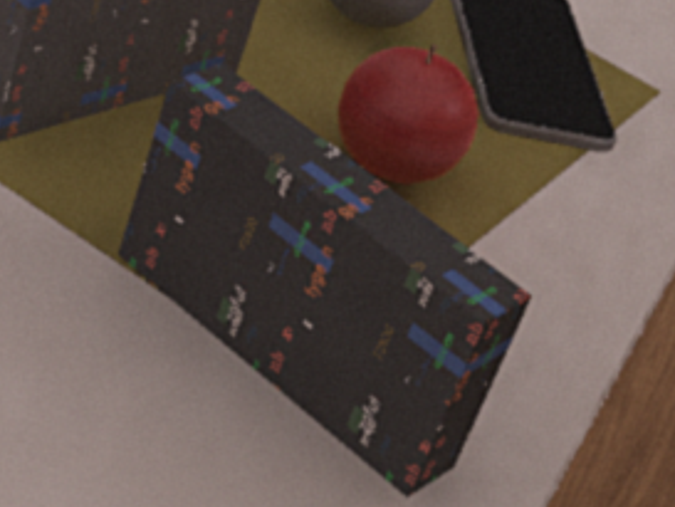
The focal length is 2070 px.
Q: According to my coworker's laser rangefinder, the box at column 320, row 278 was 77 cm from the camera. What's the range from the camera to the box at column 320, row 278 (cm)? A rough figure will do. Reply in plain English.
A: Depth: 77 cm.
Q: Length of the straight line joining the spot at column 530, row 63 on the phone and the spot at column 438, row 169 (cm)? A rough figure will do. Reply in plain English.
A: 15 cm
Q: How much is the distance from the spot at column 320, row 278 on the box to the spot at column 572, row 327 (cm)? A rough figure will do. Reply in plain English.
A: It comes to 17 cm.
